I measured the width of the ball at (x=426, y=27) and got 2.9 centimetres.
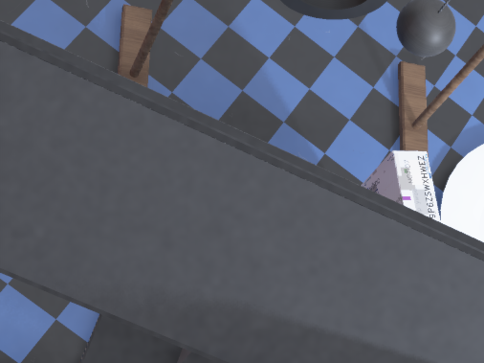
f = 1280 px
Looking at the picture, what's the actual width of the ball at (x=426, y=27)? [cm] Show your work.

True span = 2.9 cm (given)
Answer: 2.9 cm
